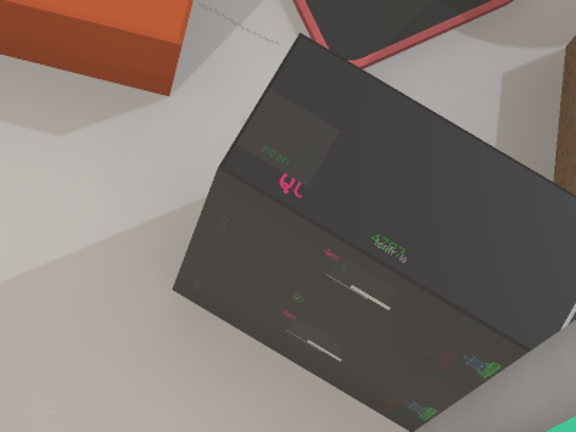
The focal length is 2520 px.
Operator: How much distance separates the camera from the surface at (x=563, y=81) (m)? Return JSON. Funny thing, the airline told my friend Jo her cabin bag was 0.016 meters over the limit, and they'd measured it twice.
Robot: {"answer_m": 0.769}
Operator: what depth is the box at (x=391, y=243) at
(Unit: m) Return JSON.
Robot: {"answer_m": 0.578}
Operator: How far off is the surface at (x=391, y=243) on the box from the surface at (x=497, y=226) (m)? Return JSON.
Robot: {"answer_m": 0.025}
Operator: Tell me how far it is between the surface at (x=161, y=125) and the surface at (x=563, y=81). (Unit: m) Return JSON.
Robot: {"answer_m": 0.123}
